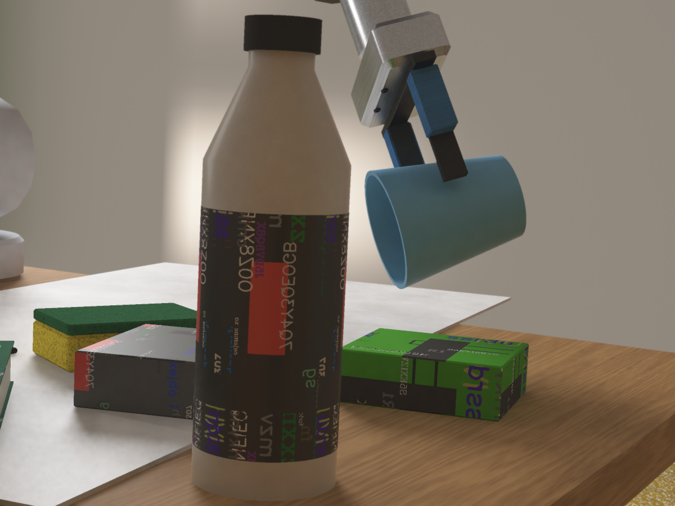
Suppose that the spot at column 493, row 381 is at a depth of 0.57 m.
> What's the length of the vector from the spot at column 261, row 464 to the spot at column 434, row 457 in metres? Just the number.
0.097
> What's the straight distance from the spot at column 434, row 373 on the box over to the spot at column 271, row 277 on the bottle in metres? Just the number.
0.173
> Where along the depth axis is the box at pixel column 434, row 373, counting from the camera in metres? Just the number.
0.579
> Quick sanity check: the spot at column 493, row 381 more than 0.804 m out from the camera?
no
